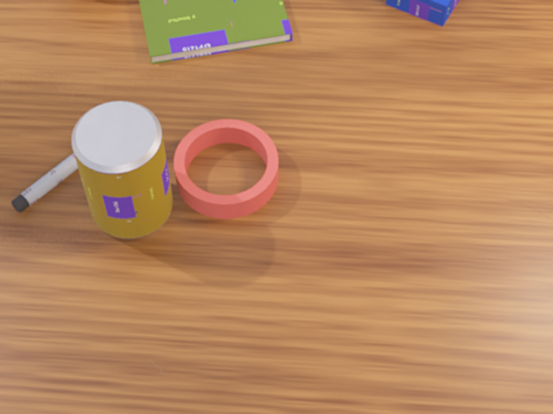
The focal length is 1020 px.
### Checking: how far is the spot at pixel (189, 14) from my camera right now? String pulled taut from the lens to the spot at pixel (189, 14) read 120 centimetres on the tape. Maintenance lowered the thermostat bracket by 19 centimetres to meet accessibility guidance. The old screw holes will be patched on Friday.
120 centimetres

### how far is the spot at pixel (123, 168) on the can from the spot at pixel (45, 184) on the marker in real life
16 centimetres

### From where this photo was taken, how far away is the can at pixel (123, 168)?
94.5 centimetres

